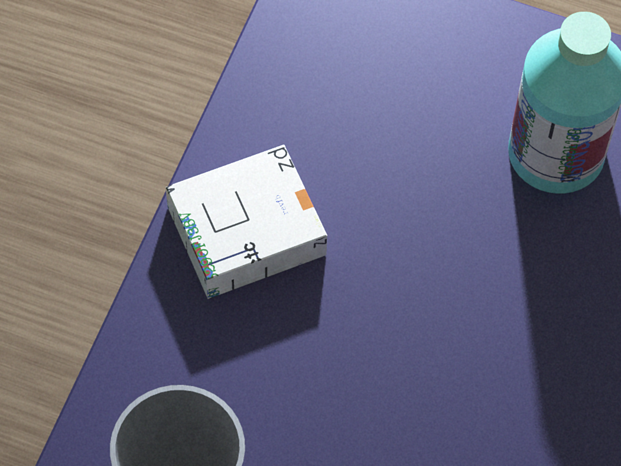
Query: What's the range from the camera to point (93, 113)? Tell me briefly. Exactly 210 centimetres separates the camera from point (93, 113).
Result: Seen from the camera, point (93, 113) lies at a depth of 210 centimetres.
